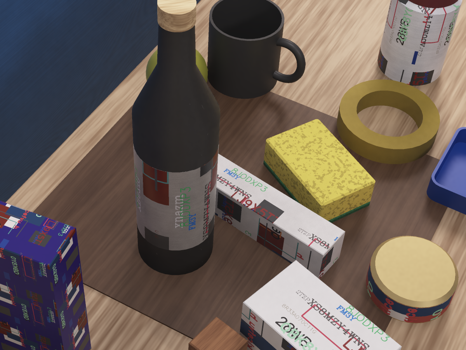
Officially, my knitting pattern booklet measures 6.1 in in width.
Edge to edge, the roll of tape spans 4.4 in.
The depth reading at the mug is 39.5 in.
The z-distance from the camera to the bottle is 29.2 in.
